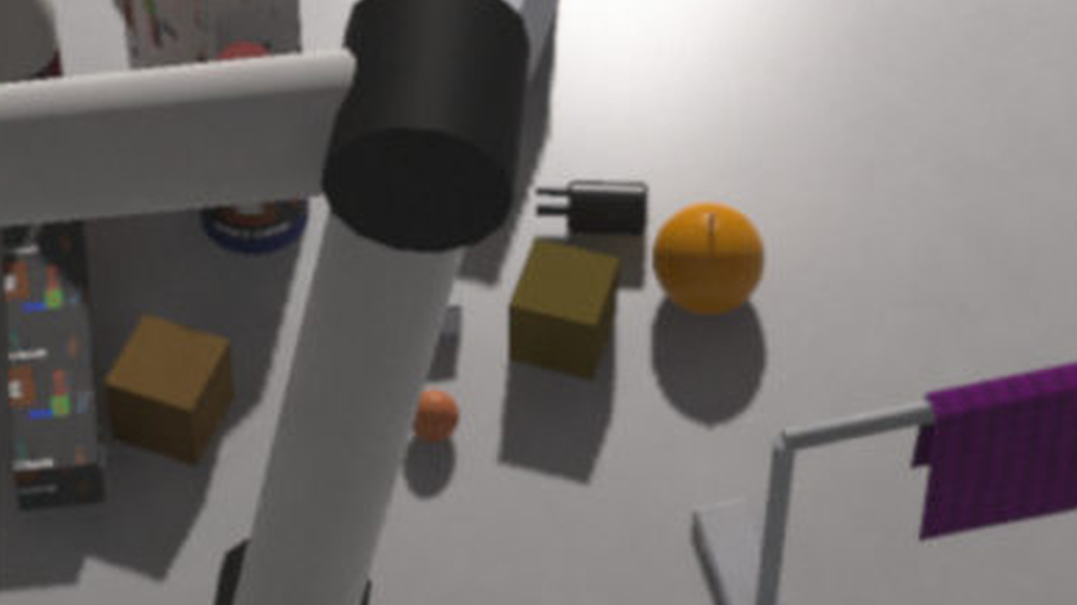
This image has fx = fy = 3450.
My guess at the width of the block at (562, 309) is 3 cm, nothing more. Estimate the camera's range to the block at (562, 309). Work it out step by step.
Physical size ≈ 5.7 cm
Edge pixels: (510, 297), (610, 320)
Size in the image = sqrt((610 - 510)^2 + (320 - 297)^2) = 103 px
Depth = focal length * physical size / size in the image = 3450 * 5.7 / 103 = 190.9 cm
